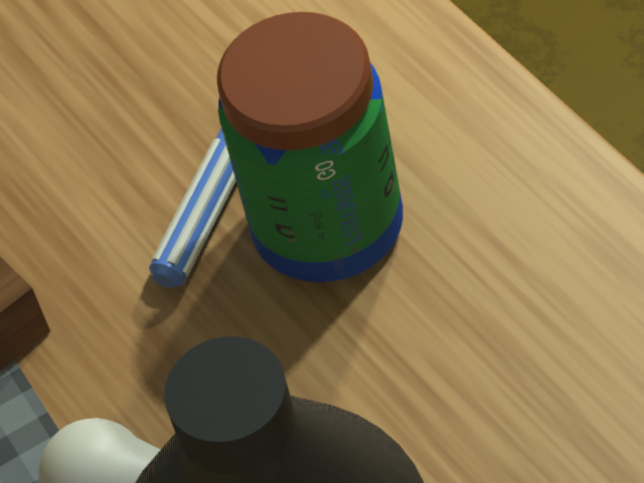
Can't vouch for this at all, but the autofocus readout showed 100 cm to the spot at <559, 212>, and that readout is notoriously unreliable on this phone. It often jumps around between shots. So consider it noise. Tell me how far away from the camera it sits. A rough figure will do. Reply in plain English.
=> That's 97 cm.
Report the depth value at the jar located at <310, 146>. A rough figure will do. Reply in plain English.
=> Its depth is about 89 cm.
